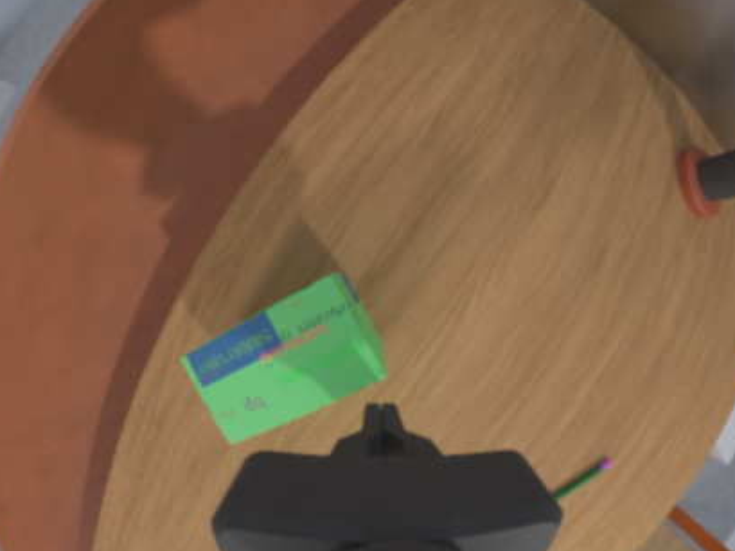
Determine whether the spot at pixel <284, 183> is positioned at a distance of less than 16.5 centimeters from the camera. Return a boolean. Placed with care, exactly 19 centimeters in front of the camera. false
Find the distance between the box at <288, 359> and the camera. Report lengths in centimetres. 12.6 centimeters
